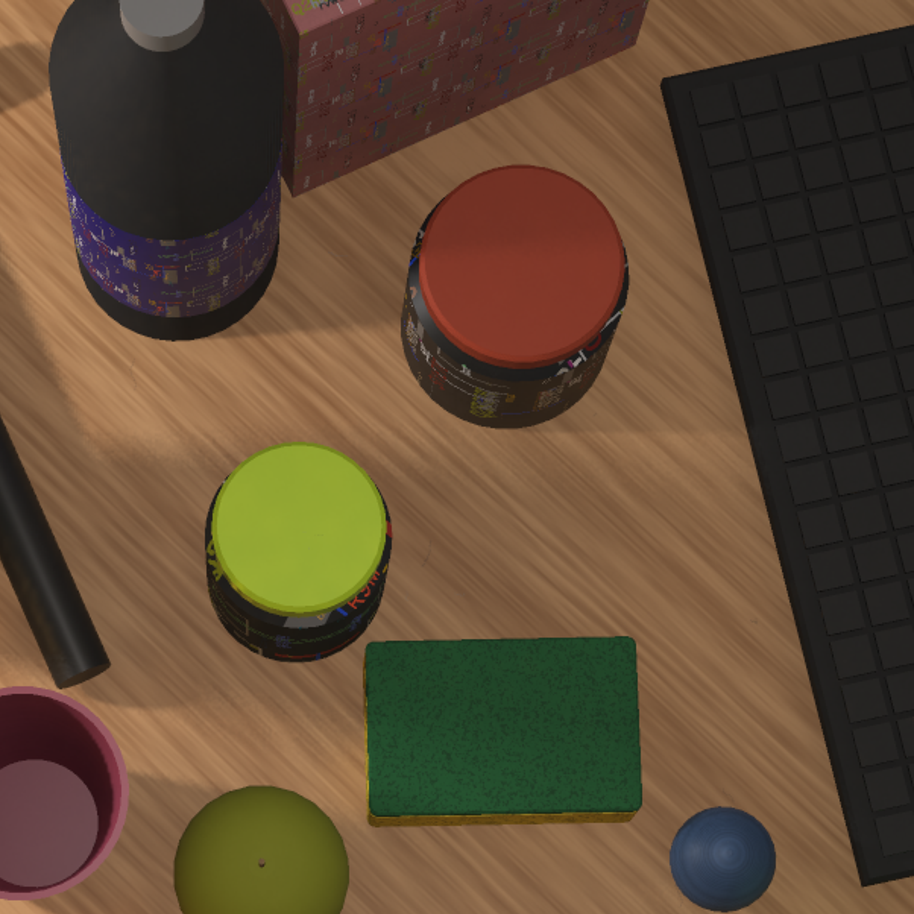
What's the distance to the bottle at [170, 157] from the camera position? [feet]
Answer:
approximately 4.5 ft
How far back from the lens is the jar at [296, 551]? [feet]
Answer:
approximately 4.9 ft
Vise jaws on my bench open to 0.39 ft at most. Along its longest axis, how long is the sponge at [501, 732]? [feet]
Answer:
approximately 0.4 ft
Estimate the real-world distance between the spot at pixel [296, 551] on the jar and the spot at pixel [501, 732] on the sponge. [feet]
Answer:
approximately 0.4 ft
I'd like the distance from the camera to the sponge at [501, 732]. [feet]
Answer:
approximately 5.1 ft
